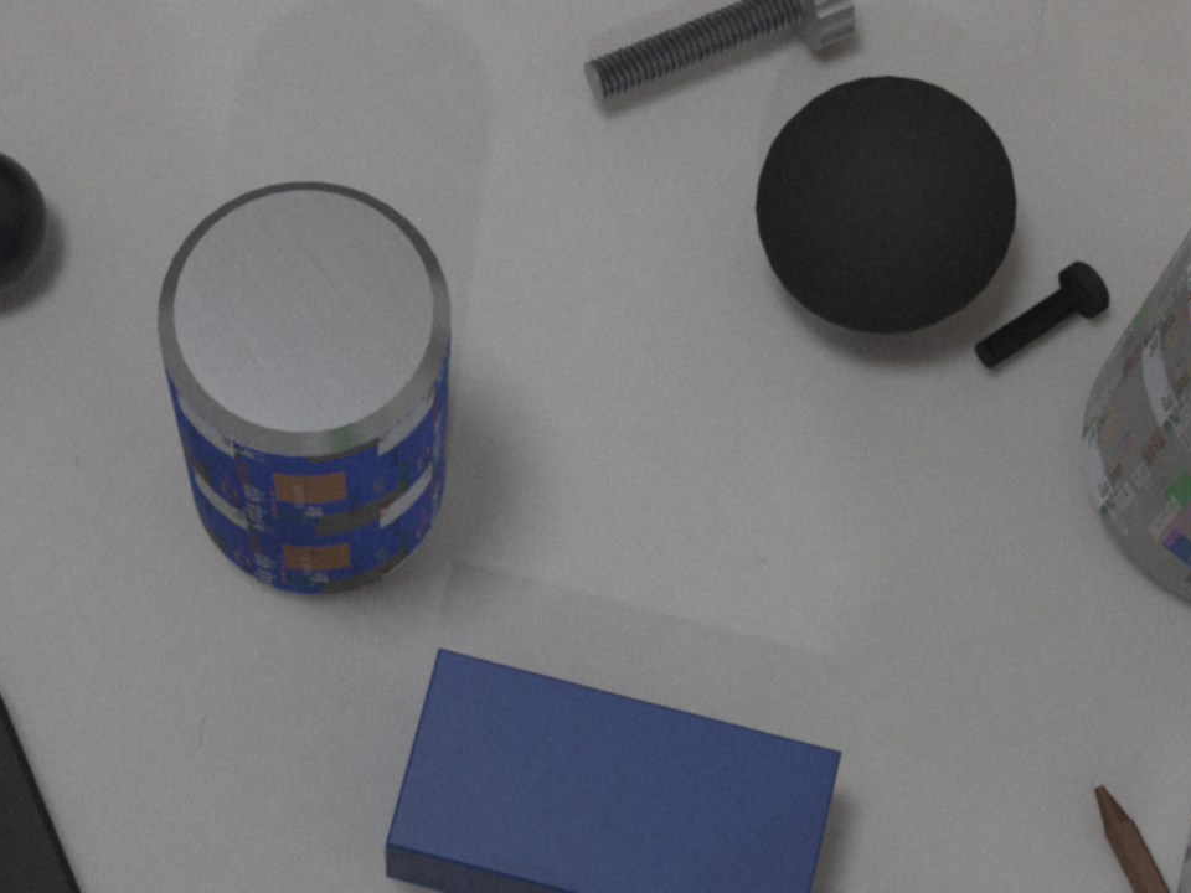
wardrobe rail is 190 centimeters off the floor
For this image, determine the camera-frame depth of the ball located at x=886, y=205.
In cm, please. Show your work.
Real size ≈ 6.5 cm
Edge pixels: (763, 164), (1008, 245)
Size in the image = √((1008 − 763)² + (245 − 164)²) = 258 px
Focal length ≈ 2940 px
Distance from the camera = focal length × real size / size in the image = 2940 × 6.5 / 258 = 74.1 cm
